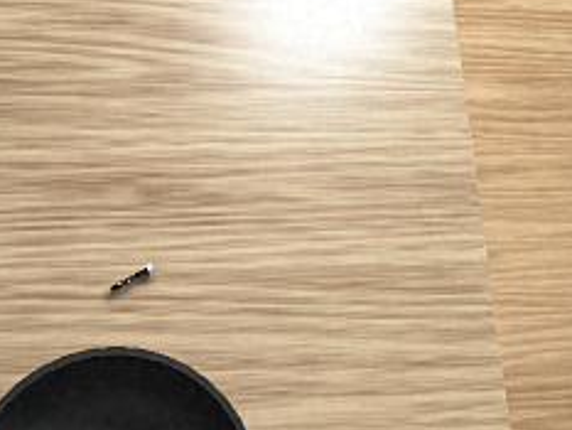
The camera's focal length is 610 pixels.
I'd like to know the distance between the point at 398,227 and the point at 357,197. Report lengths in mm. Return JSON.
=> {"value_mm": 23}
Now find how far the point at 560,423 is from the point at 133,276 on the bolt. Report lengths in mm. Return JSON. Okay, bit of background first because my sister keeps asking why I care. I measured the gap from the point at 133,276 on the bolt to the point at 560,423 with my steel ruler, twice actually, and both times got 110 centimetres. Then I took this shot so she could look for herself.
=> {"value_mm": 1100}
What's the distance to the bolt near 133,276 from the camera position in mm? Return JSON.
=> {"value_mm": 244}
